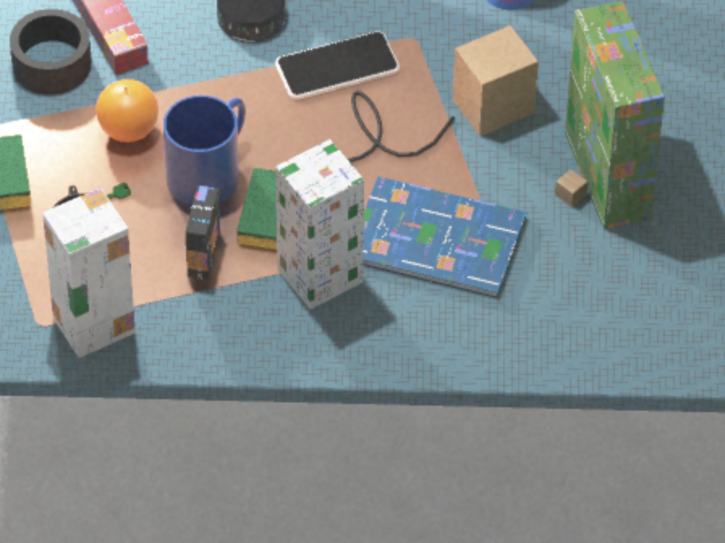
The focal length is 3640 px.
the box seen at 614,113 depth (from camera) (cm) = 415
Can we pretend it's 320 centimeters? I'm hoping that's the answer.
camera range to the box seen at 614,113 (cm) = 415
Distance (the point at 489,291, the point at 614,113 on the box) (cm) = 27
